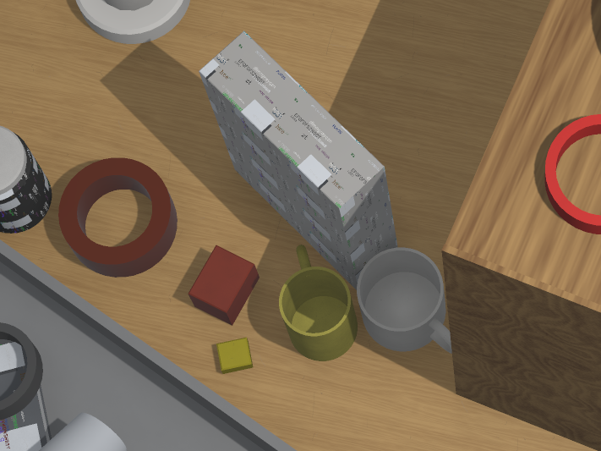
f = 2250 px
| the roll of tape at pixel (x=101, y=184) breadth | 0.4 feet. |
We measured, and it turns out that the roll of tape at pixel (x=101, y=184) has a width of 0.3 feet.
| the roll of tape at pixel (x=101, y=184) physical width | 0.3 feet. |
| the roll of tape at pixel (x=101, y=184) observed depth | 6.2 feet. |
